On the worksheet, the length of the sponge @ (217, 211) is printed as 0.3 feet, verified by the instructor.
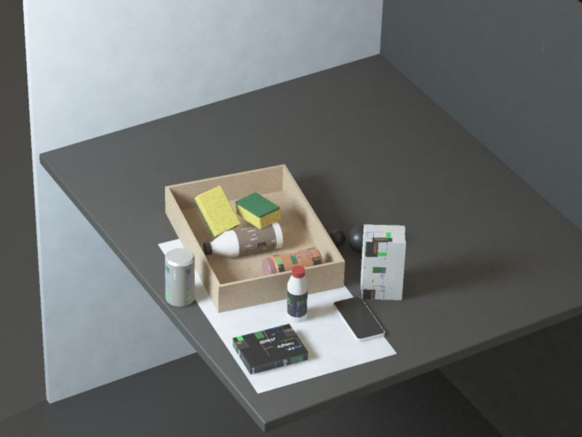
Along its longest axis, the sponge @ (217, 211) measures 0.3 feet.
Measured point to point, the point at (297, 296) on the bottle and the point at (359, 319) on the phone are 0.5 feet apart.
